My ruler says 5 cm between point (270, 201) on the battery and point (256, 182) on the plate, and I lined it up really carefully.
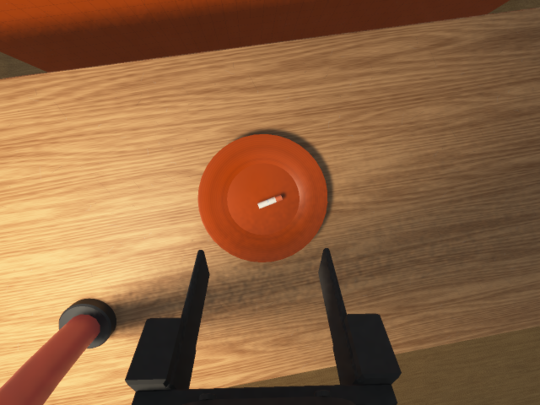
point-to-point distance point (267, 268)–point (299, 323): 16 cm
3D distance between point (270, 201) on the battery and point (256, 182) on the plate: 5 cm
